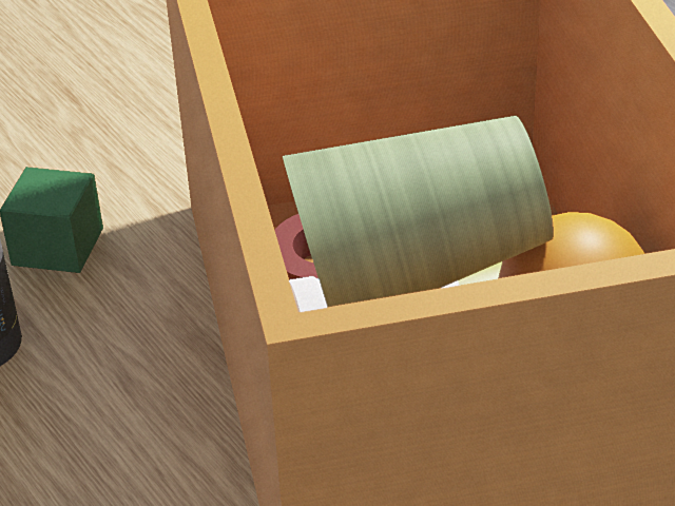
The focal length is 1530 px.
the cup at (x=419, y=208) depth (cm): 54.7
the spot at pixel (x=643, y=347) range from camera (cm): 52.8
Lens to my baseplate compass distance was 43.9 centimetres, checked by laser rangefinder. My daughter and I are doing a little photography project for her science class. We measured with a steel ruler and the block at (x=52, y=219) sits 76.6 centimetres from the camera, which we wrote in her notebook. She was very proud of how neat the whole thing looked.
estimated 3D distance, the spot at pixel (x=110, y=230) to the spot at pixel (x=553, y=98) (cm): 24.3
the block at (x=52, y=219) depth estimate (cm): 76.6
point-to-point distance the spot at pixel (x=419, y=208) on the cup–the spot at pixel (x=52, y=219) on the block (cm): 27.8
